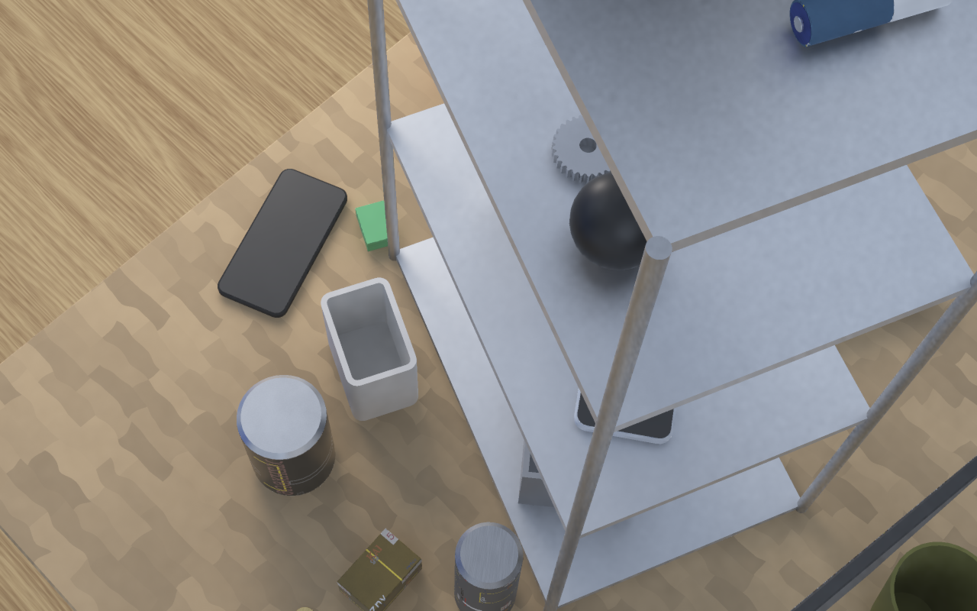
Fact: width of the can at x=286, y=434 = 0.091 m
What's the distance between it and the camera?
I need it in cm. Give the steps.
True size ≈ 9.1 cm, as given
Opposite edges: (244, 446), (329, 424)
Apparent size = √((329 − 244)² + (446 − 424)²) = 88 px
Focal length ≈ 1420 px
Distance = focal length × true size / apparent size = 1420 × 9.1 / 88 = 146.8 cm
